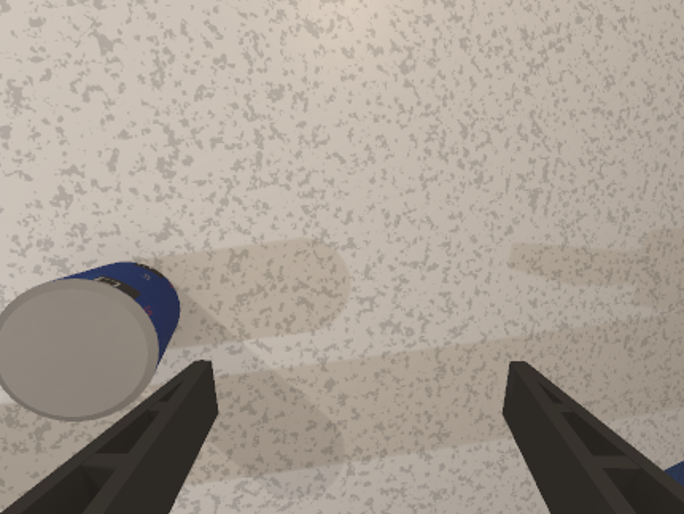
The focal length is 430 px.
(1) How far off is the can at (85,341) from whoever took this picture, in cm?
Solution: Around 19.2 cm.
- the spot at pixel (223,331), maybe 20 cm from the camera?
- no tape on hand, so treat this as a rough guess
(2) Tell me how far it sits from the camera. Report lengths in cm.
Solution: Around 32.6 cm.
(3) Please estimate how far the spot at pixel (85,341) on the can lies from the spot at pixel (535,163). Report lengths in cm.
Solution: Around 36.9 cm.
